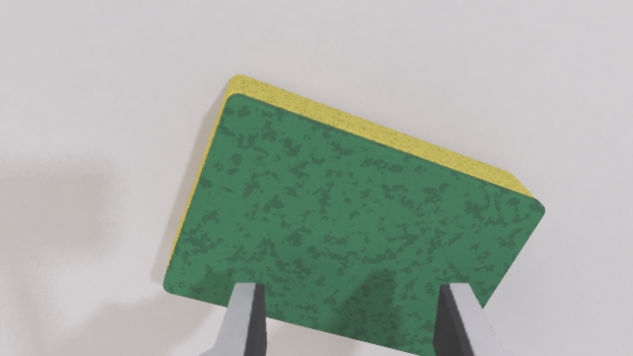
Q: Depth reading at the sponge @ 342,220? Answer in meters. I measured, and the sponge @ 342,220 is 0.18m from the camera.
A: 0.18m
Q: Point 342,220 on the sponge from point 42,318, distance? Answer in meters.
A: Around 0.135m
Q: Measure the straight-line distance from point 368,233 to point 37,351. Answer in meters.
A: Around 0.152m
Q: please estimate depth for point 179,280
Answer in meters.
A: Around 0.184m
